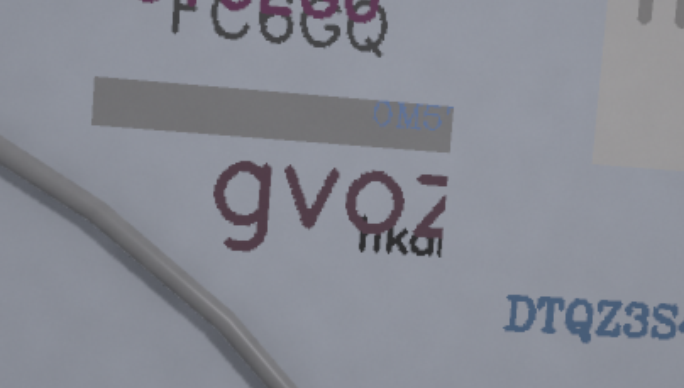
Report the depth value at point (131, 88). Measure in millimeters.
203 mm
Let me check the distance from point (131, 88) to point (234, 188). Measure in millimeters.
33 mm
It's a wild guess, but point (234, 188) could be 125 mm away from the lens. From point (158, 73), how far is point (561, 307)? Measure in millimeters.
113 mm
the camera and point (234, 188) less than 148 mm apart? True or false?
False
